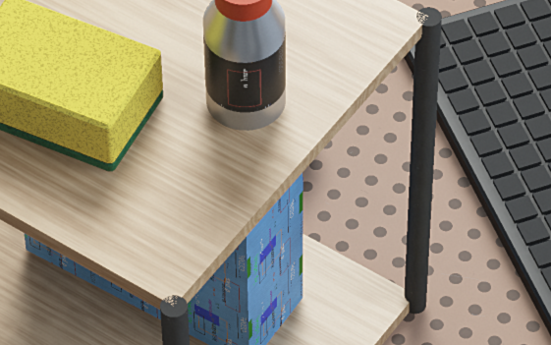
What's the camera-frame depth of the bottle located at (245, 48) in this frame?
About 1.56 metres.

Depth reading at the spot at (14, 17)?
Roughly 1.61 metres from the viewpoint.

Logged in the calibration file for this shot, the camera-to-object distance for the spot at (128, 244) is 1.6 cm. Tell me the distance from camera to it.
That 1.6 cm doesn't fit this picture. I'd estimate 1.56 metres.

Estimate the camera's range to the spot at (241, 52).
About 1.56 metres.

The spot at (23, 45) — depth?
Maybe 1.6 metres.

